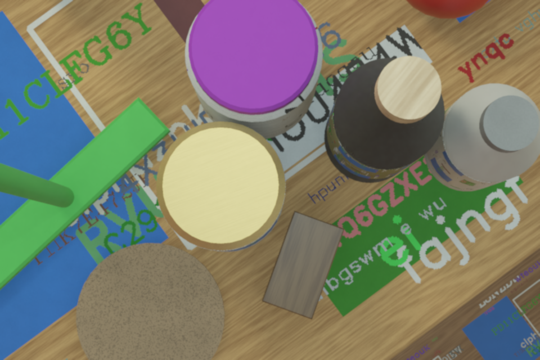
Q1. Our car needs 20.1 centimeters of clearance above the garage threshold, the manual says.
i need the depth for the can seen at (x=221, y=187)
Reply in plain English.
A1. In camera coordinates, the can seen at (x=221, y=187) has a depth of 68.4 centimeters.

